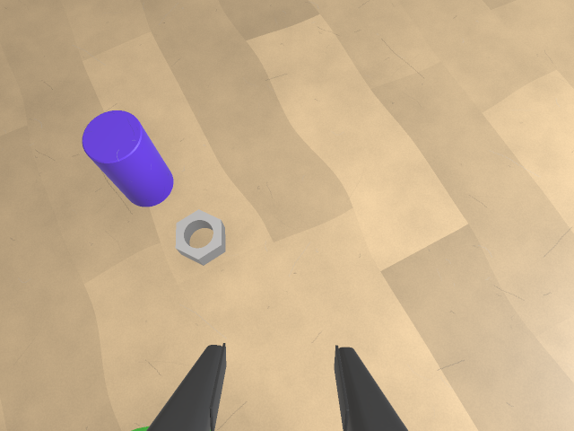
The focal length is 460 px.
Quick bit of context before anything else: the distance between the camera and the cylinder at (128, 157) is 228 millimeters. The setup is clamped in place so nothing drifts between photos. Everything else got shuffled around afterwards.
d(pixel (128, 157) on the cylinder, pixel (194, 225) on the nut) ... 57 millimeters
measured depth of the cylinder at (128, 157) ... 228 millimeters
